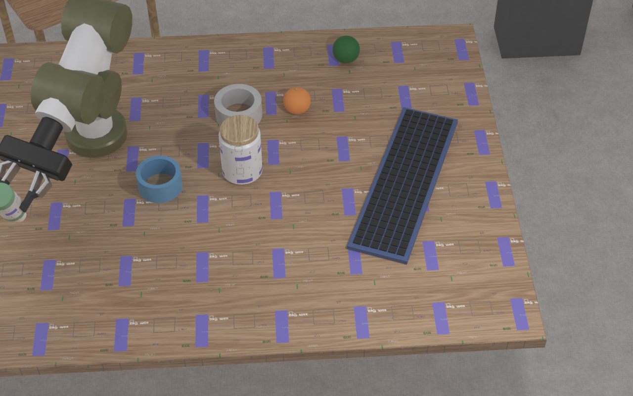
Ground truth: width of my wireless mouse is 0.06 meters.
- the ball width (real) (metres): 0.06
